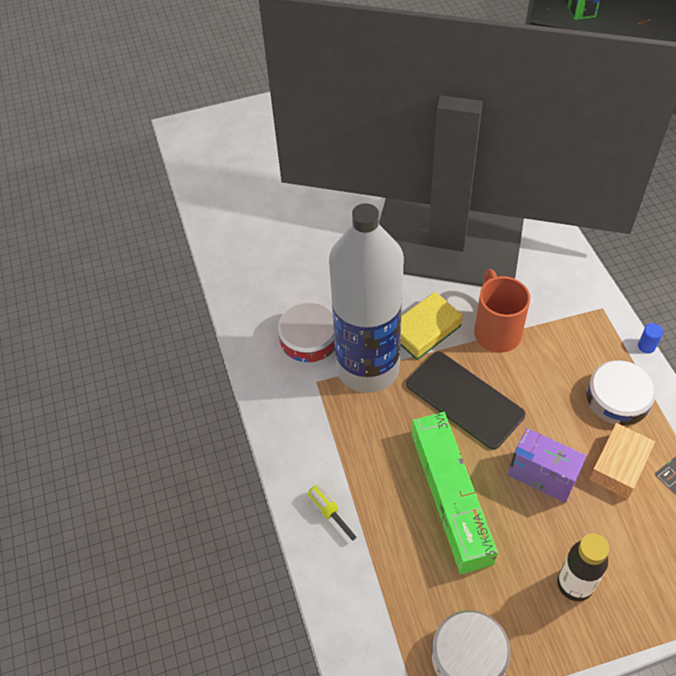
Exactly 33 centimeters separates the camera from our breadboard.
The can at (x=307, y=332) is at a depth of 121.8 centimeters.
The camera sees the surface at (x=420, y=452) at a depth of 112.3 centimeters.
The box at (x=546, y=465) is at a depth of 106 centimeters.
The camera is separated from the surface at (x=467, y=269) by 130.2 centimeters.
